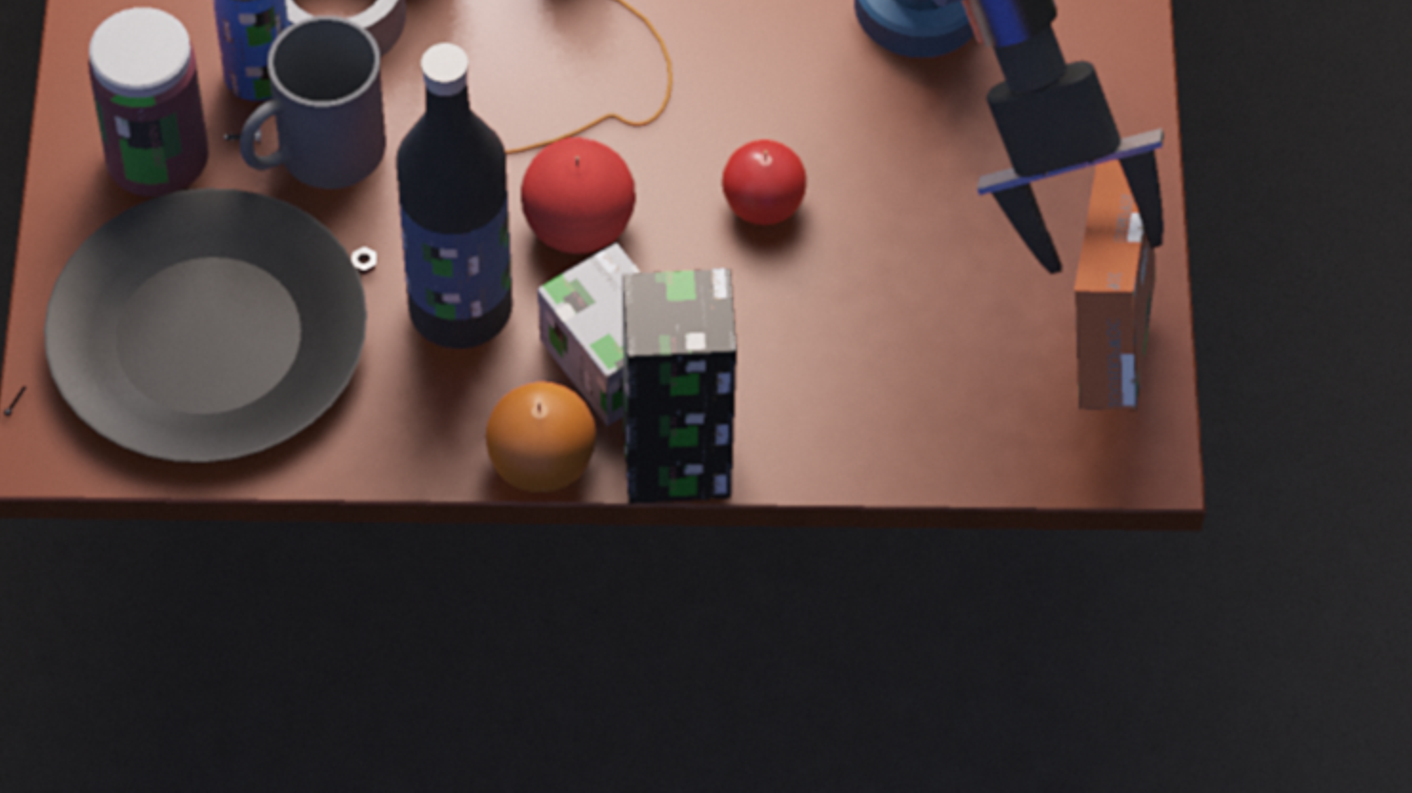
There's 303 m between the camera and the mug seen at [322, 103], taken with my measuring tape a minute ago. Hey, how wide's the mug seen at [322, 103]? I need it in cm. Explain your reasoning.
303 m can't be right, so I'll go by the picture.
Depth ~ 303.3 cm
Edge pixels: (272, 85), (383, 119)
Size in the image = sqrt((383 - 272)**2 + (119 - 85)**2) = 116 px
Focal length ~ 4220 px
Real size = depth * size in the image / focal length = 303.3 * 116 / 4220 = 8.3 cm
